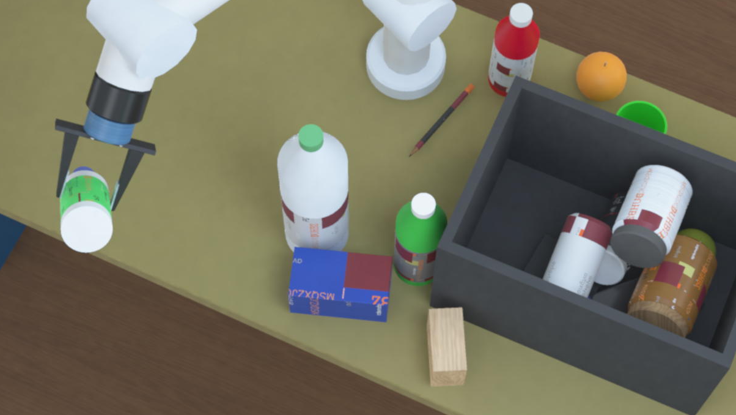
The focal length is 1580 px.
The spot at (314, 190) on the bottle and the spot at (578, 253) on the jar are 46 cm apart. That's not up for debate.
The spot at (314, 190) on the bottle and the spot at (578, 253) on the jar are 46 cm apart.
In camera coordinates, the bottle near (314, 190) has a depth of 259 cm.
